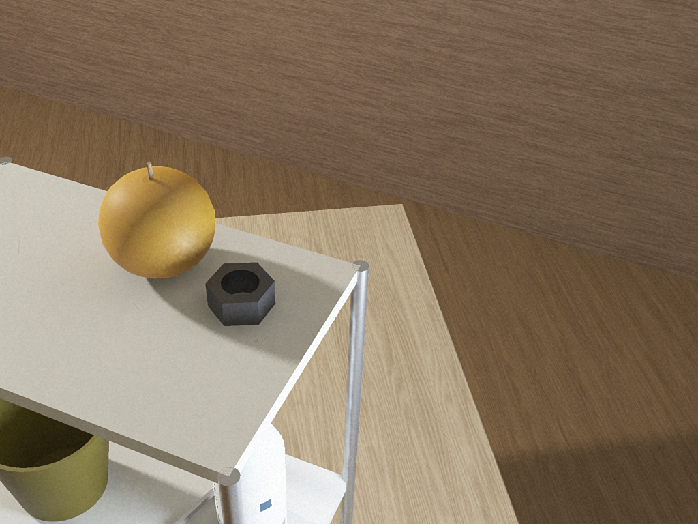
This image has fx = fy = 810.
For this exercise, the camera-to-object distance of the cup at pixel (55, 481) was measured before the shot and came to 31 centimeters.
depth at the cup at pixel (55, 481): 31 centimeters
